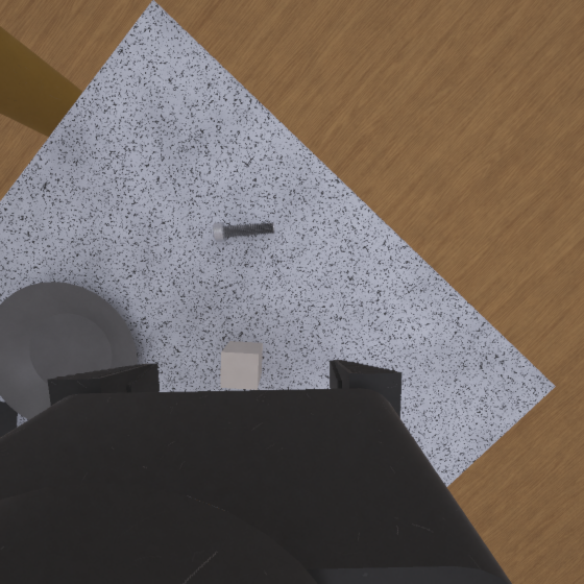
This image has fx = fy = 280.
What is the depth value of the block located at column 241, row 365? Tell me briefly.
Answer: Roughly 0.267 metres.
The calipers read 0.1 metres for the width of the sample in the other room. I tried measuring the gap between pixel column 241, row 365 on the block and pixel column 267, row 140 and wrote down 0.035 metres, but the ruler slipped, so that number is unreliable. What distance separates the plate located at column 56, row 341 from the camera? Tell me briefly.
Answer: About 0.297 metres.
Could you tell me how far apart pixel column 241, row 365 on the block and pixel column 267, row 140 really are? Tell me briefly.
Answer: Looks like 0.219 metres.
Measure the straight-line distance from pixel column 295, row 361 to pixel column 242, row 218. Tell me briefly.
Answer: 0.158 metres or so.
